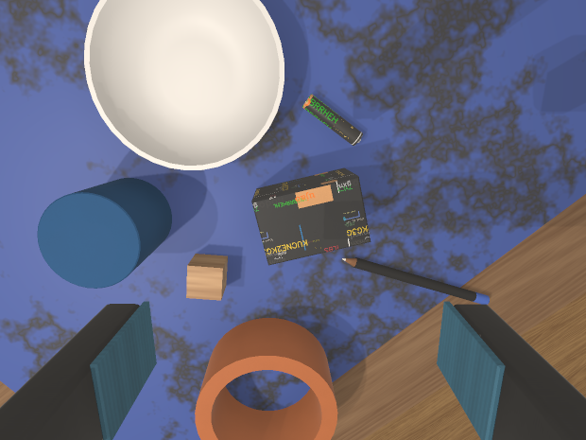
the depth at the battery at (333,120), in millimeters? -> 233 millimetres.
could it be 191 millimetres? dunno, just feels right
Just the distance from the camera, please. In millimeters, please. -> 233 millimetres.
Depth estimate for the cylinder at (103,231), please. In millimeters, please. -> 194 millimetres.
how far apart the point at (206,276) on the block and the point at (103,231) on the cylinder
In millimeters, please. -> 74 millimetres.
